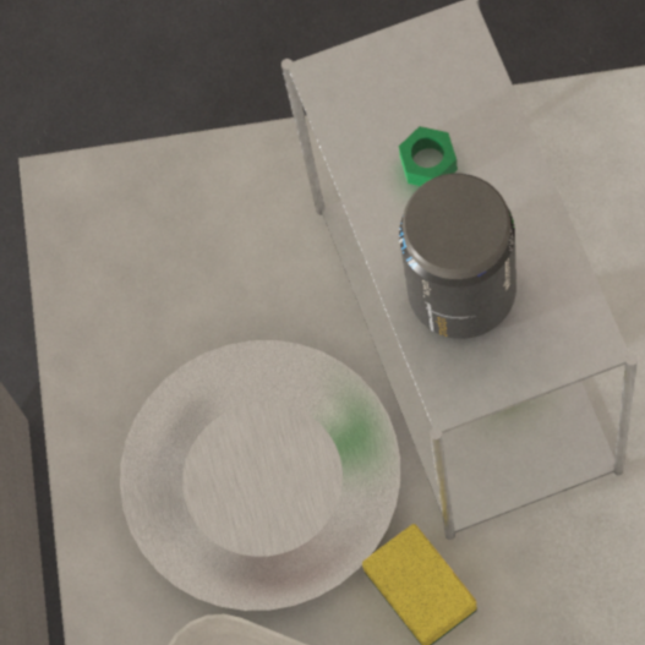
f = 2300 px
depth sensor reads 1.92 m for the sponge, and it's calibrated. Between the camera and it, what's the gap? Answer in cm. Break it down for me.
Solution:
Depth = 192.0 cm (as stated)
So the depth is 192.0 cm.
